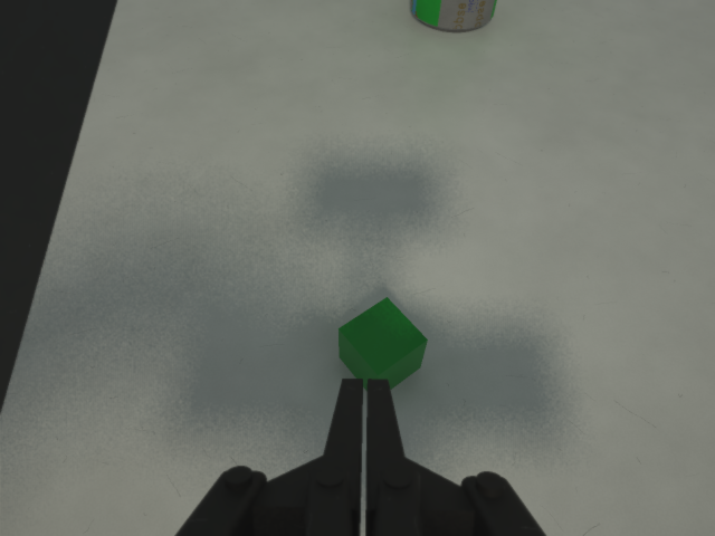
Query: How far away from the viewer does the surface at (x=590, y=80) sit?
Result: 34.6 cm.
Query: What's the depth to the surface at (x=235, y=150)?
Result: 29.7 cm.
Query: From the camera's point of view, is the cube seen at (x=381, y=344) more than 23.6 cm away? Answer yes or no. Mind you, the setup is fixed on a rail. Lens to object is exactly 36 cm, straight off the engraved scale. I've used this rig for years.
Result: Yes.
